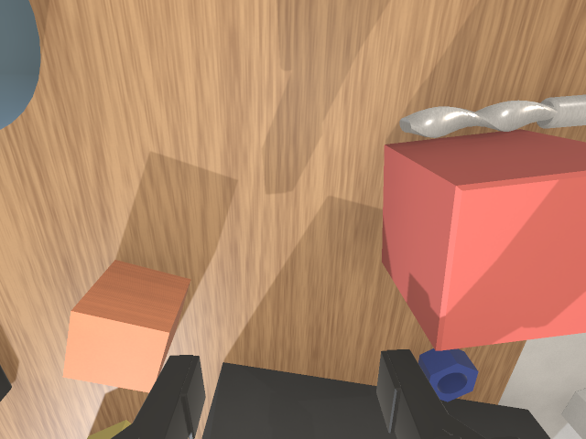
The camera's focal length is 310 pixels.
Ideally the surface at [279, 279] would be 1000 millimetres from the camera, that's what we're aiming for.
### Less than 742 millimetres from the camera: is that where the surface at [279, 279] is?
Yes.

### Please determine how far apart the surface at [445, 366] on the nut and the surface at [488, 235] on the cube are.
112 millimetres.

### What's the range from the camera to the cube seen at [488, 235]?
81 millimetres.

